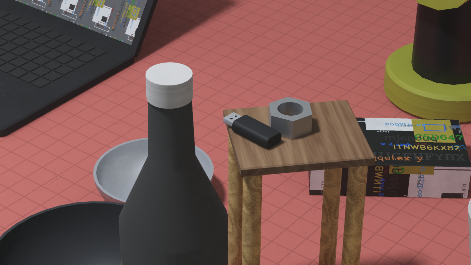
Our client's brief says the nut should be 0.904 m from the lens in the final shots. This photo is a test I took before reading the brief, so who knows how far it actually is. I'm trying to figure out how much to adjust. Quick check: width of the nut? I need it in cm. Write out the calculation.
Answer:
Depth ≈ 83.6 cm
Edges: (268, 118), (312, 118)
Apparent span = 312 - 268 = 44 px
Focal length ≈ 1080 px
Real span = depth * apparent span / focal length = 83.6 * 44 / 1080 = 3.4 cm
